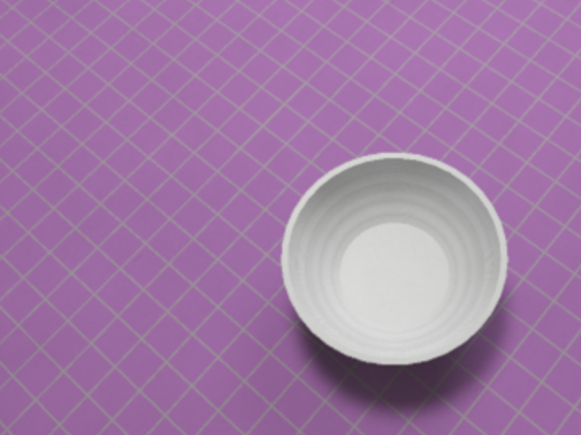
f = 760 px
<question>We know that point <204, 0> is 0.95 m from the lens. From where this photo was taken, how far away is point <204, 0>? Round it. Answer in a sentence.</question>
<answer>Along the camera's viewing axis, point <204, 0> is 0.95 m out.</answer>
